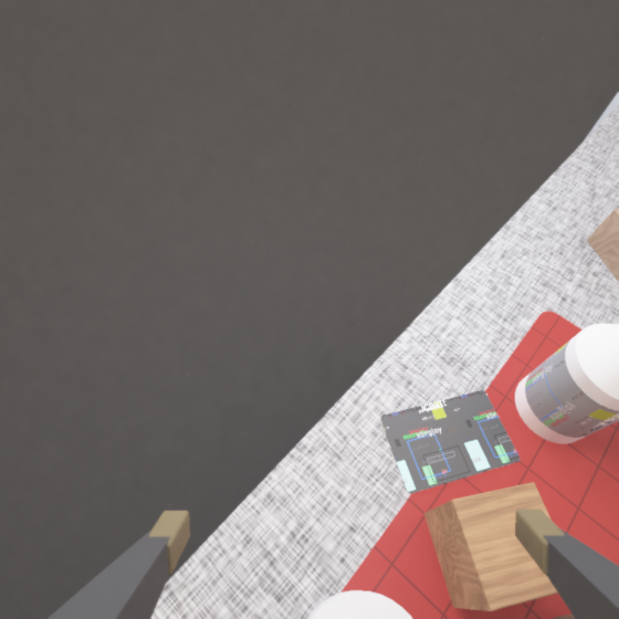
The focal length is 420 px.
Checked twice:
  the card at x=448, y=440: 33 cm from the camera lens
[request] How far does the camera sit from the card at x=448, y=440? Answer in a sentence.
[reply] You said it's 33 cm.
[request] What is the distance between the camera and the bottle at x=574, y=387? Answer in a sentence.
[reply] The depth is 28.8 cm.
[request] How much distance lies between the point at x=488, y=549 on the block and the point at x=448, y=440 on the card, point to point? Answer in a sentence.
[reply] I get 9.6 cm.
